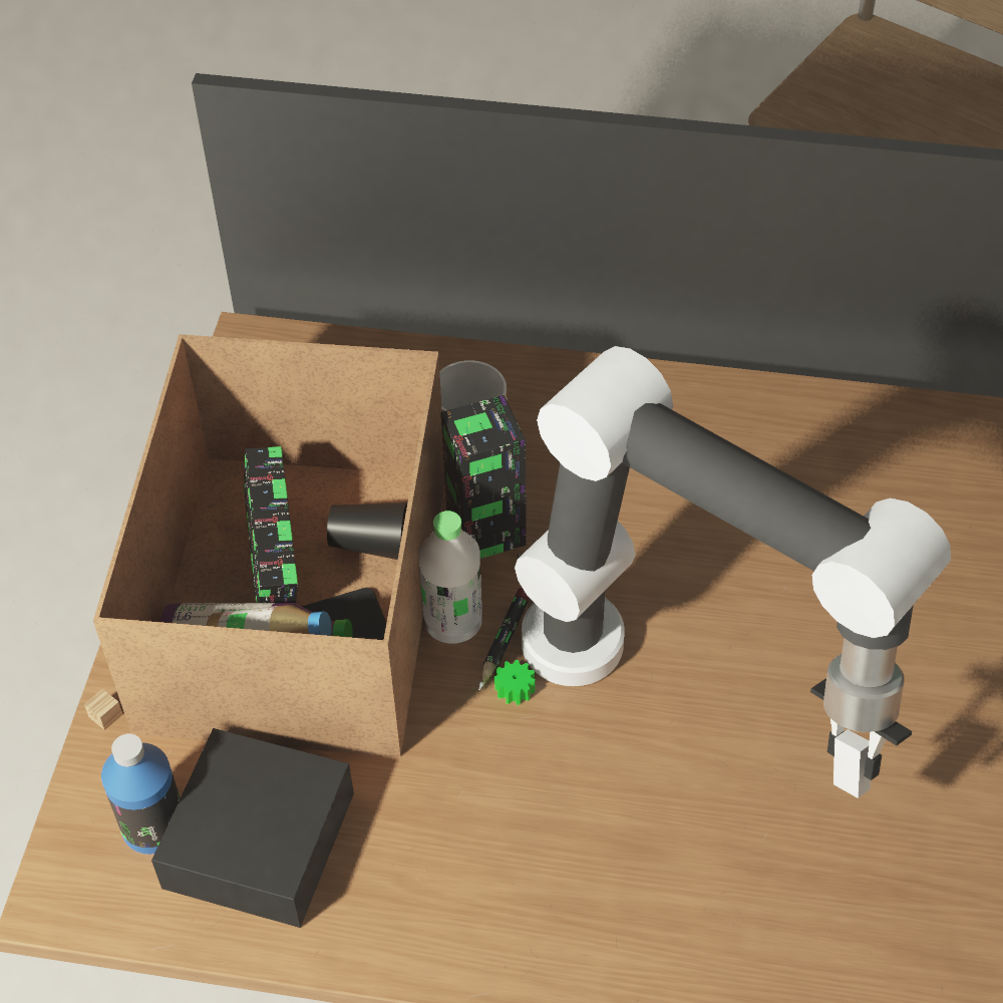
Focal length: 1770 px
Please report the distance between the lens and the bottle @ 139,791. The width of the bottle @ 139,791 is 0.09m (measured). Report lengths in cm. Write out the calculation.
Physical span = 9.0 cm (given)
Edge pixels: (110, 803), (175, 782)
Span in the image = sqrt((175 - 110)^2 + (803 - 782)^2) = 68 px
Distance = focal length * physical span / span in the image = 1770 * 9.0 / 68 = 234.3 cm
